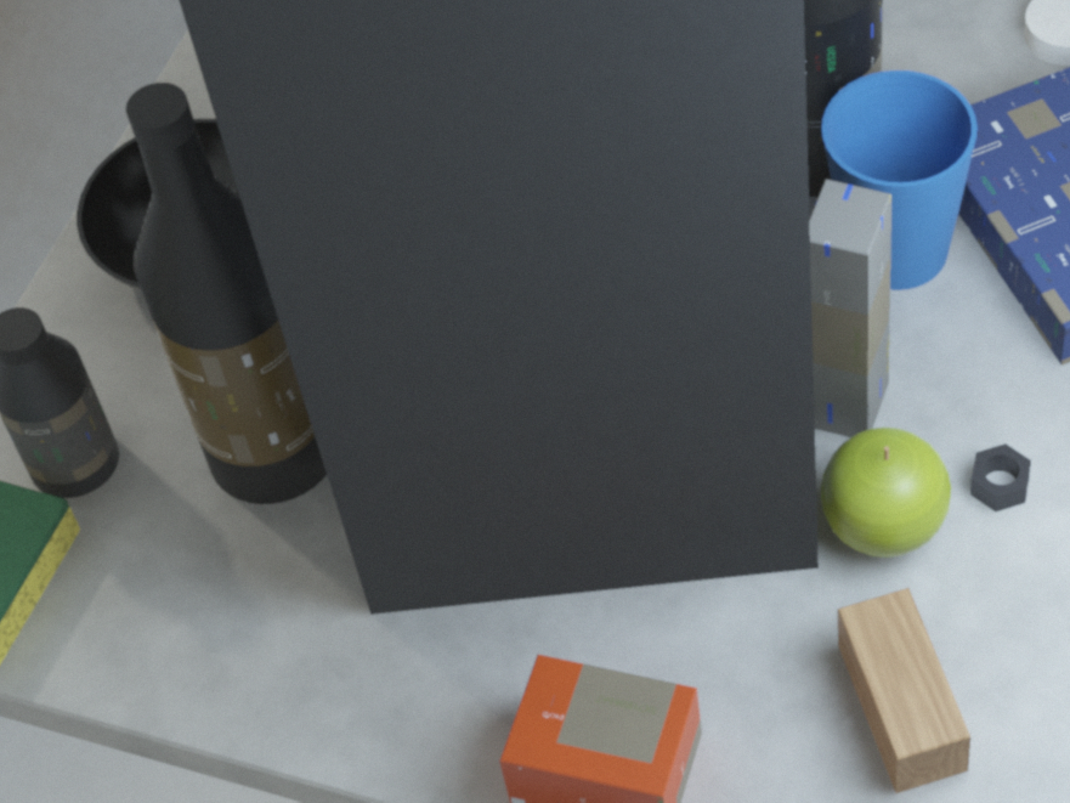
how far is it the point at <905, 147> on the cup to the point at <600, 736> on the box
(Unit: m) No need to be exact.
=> 0.4
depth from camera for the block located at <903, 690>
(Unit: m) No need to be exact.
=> 1.3
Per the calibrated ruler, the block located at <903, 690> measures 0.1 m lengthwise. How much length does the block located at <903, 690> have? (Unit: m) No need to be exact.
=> 0.1
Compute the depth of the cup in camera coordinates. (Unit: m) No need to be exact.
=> 1.5
